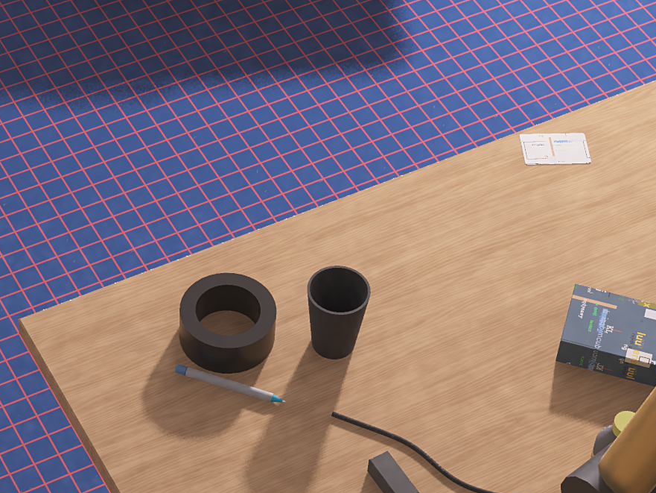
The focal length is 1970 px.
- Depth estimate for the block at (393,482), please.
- 2.17m or so.
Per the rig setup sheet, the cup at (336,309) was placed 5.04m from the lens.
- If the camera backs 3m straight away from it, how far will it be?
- That comes to 8.04m.
